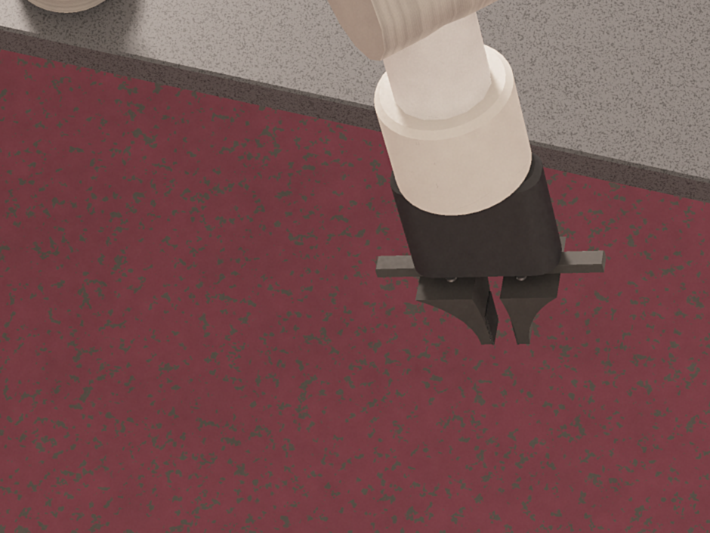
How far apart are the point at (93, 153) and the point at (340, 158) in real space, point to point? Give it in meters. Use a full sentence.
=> The segment joining the point at (93, 153) and the point at (340, 158) has a length of 0.24 m.
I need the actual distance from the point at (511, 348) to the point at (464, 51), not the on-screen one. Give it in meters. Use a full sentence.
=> The segment joining the point at (511, 348) and the point at (464, 51) has a length of 1.43 m.
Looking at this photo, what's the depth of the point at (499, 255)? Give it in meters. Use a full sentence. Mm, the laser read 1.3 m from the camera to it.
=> The distance from the camera to the point at (499, 255) is 1.3 m.
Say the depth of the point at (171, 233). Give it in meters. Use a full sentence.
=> The camera sees the point at (171, 233) at a depth of 2.66 m.
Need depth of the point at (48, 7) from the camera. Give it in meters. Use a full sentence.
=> Measured from the camera, the point at (48, 7) is 1.83 m away.
